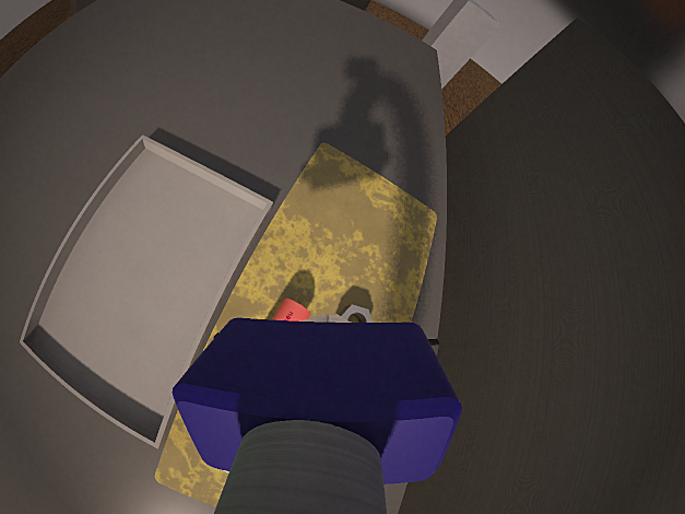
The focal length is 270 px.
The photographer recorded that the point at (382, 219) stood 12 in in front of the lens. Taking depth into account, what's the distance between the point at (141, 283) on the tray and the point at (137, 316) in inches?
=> 1.1 in
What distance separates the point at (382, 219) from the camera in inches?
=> 12 in
